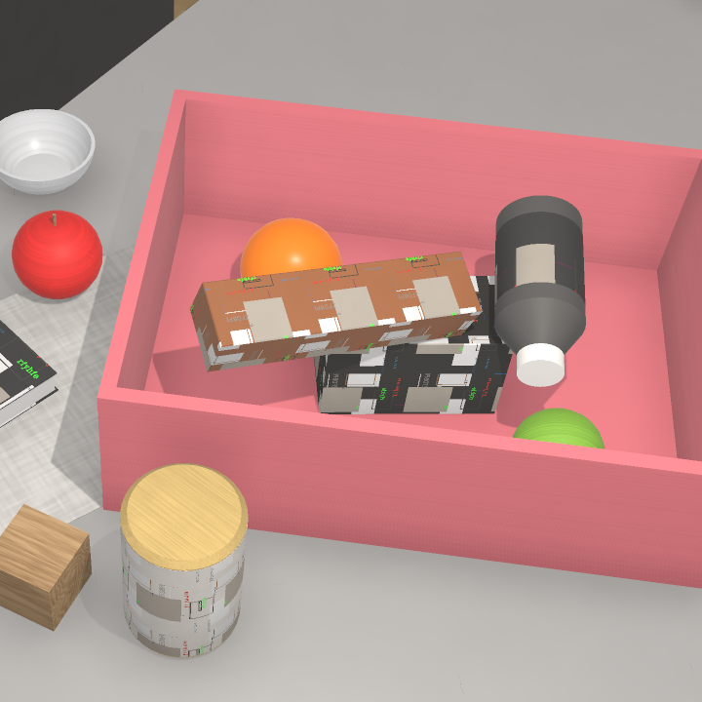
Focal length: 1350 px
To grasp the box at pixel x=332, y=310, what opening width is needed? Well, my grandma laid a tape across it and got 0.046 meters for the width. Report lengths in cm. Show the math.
True size ≈ 4.6 cm, as given
No estimate is needed, so the answer is 4.6 cm.
